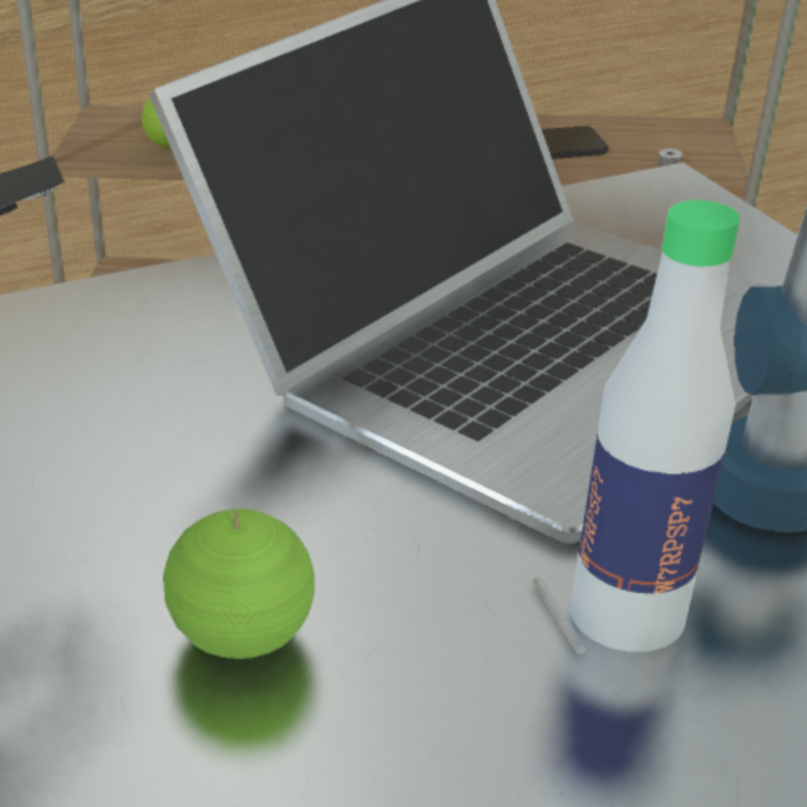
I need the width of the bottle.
I'd say 58 mm.
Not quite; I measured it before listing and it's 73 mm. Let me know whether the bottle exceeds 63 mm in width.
yes
